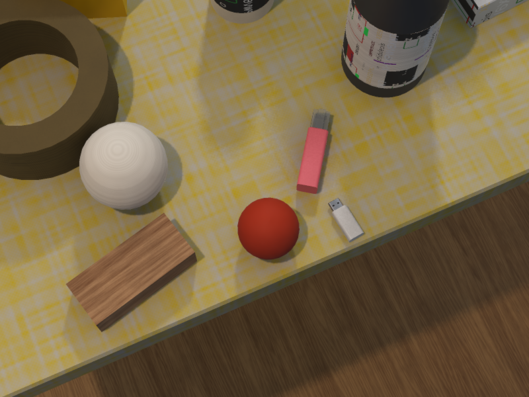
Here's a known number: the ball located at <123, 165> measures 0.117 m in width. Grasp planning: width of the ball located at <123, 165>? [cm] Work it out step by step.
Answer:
Real size = 11.7 cm (given)
No estimate is needed, so the answer is 11.7 cm.
